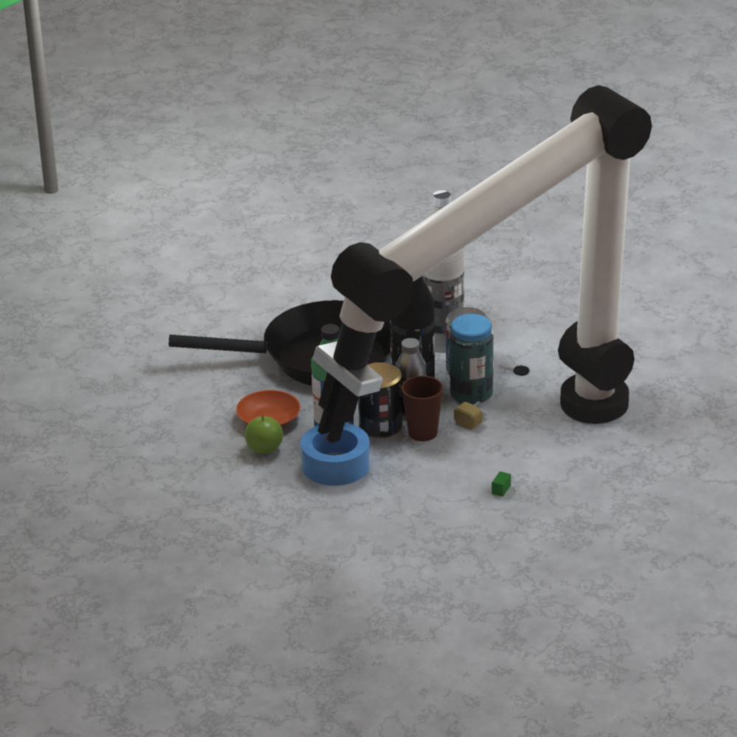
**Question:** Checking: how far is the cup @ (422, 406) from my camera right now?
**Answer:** It's roughly 396 cm from the lens.

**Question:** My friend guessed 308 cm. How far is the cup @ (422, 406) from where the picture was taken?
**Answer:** Roughly 396 cm from the viewpoint.

